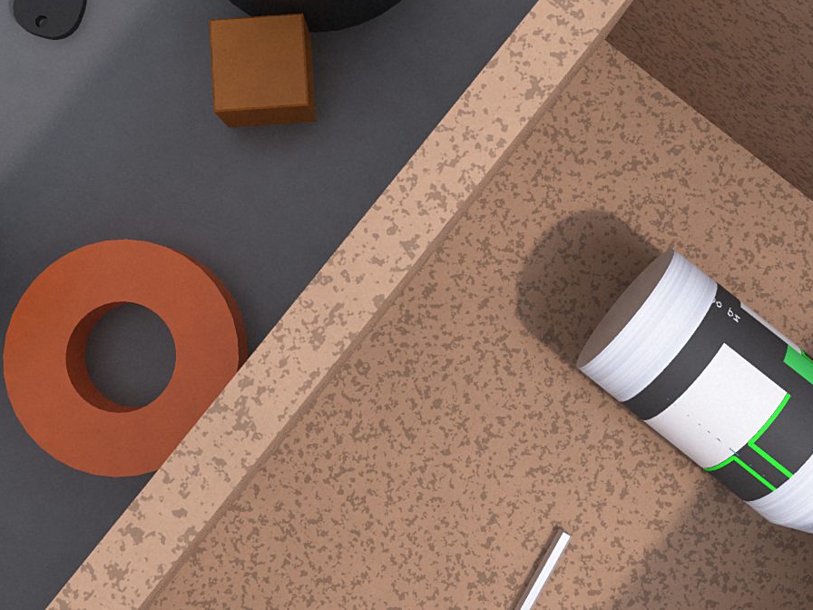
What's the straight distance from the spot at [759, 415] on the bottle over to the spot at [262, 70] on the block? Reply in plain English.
Straight line: 167 mm.

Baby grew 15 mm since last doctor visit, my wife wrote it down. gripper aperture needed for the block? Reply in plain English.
Looks like 29 mm.

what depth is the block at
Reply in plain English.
That's 317 mm.

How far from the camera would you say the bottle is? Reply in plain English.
The camera is 288 mm from the bottle.

